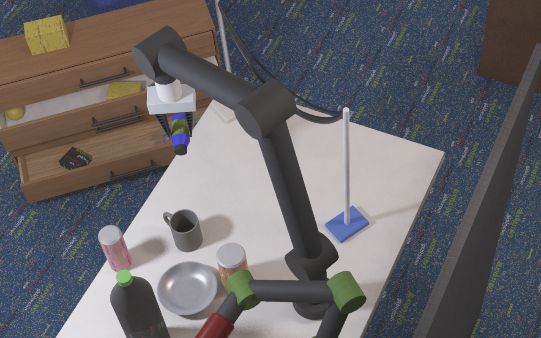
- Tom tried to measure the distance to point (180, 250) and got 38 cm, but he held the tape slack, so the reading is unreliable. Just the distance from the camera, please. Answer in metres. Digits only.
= 2.15
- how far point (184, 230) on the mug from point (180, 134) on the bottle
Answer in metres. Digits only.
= 0.25
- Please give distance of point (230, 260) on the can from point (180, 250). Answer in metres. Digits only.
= 0.21
